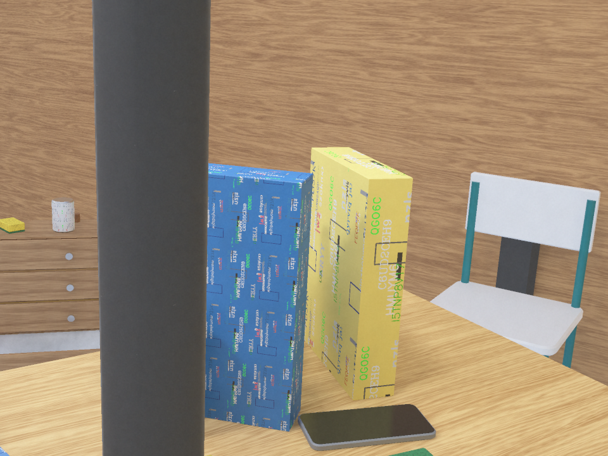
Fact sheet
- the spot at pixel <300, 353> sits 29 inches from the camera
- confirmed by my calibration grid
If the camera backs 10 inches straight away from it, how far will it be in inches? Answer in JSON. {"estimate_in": 39}
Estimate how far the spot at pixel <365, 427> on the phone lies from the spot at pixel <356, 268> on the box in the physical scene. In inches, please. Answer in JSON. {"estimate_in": 5.9}
